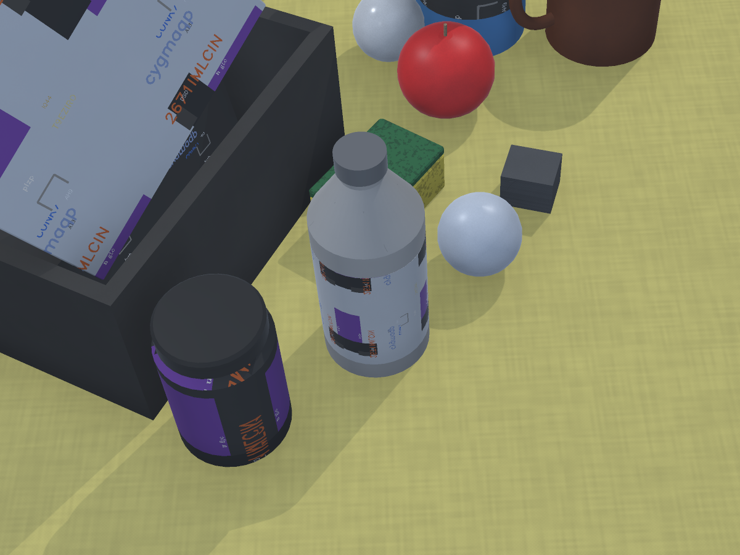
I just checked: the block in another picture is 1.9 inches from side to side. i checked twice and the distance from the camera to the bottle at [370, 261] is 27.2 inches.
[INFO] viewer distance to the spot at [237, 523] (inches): 28.5
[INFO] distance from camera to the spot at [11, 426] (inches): 30.6
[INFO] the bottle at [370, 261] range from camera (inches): 27.2
